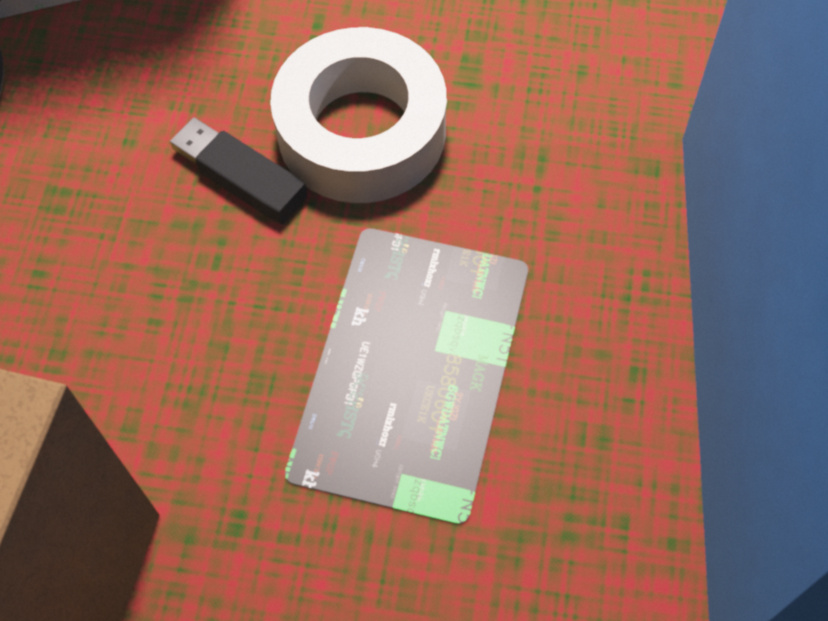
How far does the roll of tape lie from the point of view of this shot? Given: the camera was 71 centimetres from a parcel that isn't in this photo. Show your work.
True size ≈ 5.4 cm
Edge pixels: (272, 115), (445, 115)
Size in the image = 445 − 272 = 173 px
Focal length ≈ 1190 px
Distance from the camera = focal length × true size ÷ size in the image = 1190 × 5.4 ÷ 173 = 37.1 cm
